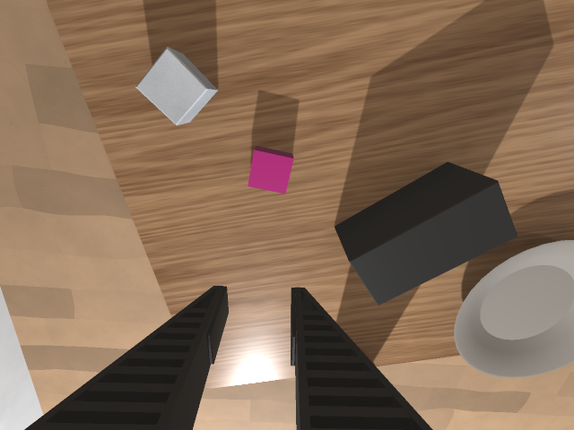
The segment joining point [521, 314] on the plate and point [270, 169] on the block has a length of 322 millimeters.
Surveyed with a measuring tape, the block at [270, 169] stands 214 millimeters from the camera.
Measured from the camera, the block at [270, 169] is 214 millimeters away.
